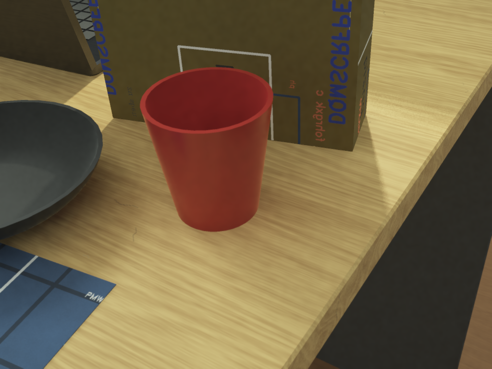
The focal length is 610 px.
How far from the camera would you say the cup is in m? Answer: ~0.336 m
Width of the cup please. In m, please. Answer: ~0.067 m
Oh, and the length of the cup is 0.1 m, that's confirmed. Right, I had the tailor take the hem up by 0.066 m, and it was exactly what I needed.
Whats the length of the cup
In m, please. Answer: 0.1 m
